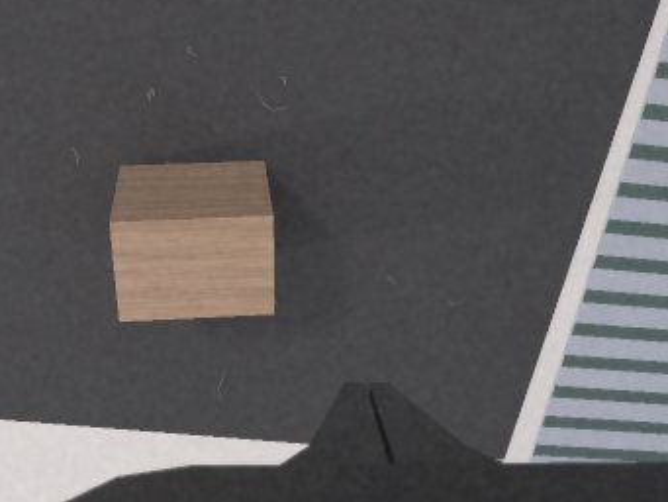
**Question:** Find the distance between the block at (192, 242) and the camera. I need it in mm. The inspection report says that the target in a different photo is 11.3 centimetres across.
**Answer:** 234

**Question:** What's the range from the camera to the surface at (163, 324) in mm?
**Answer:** 286

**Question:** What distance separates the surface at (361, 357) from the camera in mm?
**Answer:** 301

